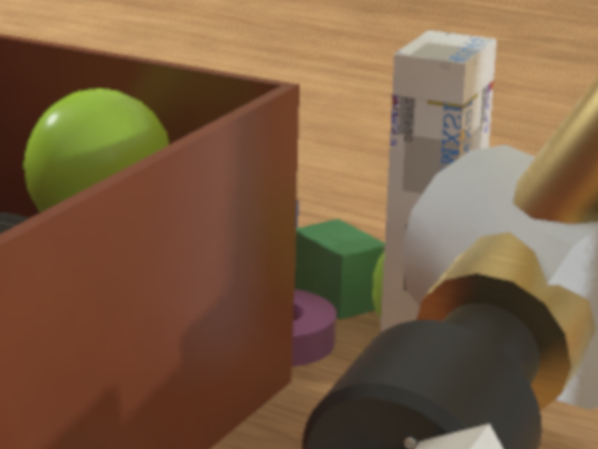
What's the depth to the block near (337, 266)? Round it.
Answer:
102cm
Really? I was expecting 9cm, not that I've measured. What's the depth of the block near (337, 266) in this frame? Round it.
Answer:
102cm
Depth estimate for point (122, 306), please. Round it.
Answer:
77cm
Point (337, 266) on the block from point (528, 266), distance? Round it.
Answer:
30cm
